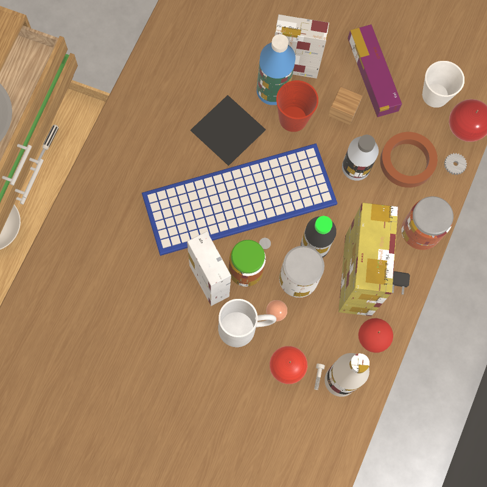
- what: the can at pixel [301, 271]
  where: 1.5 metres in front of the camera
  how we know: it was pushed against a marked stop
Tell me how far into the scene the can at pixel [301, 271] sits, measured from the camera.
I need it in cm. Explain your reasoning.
Distance from the camera ~ 150.0 cm (your figure)
No estimate is needed, so the answer is 150.0 cm.
